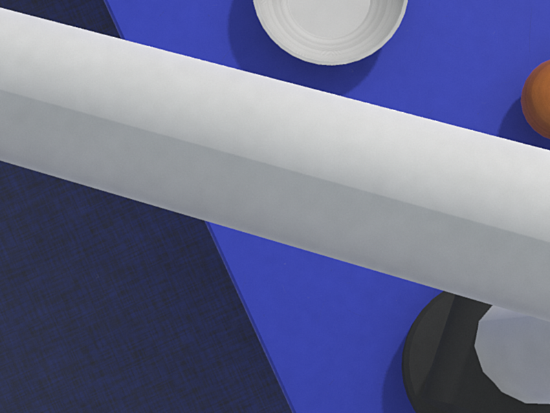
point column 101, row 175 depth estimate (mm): 1063
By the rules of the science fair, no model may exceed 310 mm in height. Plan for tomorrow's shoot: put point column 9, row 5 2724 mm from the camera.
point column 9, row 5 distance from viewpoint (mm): 2685
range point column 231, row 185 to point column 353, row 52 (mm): 680
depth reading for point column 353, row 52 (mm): 1687
